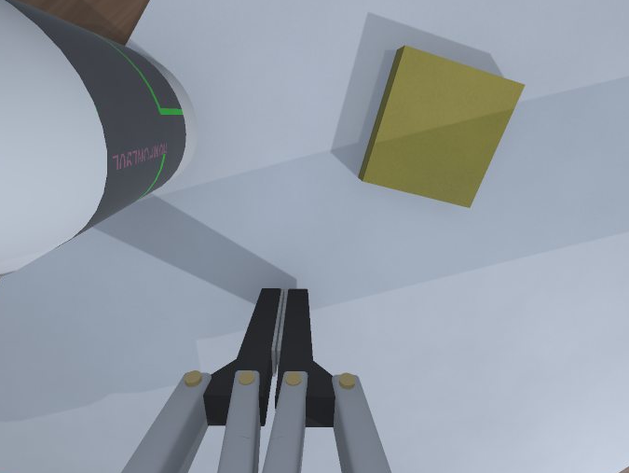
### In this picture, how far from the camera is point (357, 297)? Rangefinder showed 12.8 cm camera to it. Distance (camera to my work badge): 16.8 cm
12.8 cm

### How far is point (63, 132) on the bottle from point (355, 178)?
roughly 8.5 cm

